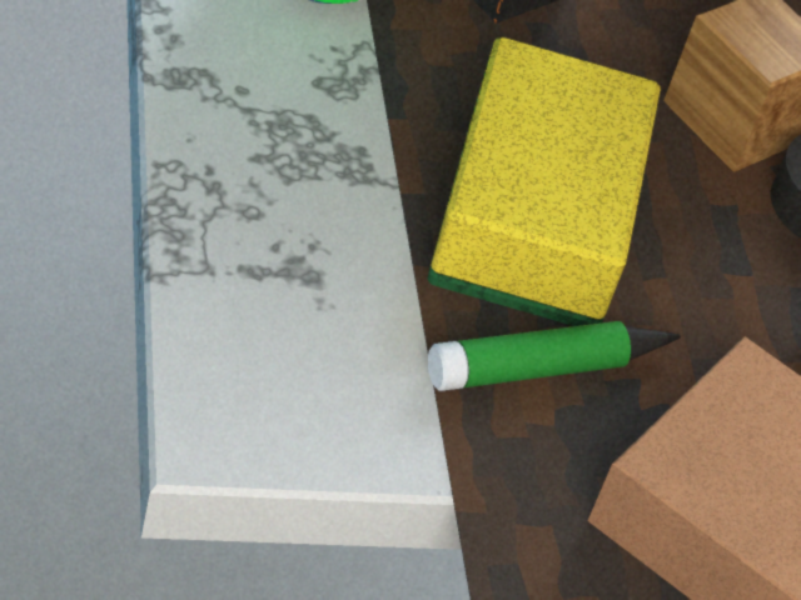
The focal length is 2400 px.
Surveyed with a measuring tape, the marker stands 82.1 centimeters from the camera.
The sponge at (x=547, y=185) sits 84.2 centimeters from the camera.
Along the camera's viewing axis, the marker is 82.1 centimeters out.
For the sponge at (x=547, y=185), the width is 6.4 centimeters.
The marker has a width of 1.6 centimeters.
